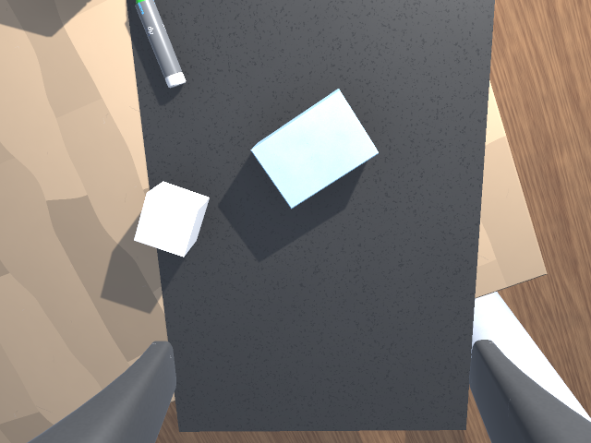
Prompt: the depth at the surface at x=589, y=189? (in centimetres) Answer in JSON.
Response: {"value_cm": 108.2}

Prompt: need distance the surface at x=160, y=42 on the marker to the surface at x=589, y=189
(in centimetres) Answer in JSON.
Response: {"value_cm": 99.1}

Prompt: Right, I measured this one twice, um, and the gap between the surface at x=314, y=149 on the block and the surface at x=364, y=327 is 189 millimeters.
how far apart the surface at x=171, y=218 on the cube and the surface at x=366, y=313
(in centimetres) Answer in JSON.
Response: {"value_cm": 20.2}

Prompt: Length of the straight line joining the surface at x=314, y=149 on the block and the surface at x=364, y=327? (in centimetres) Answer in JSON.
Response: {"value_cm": 18.9}

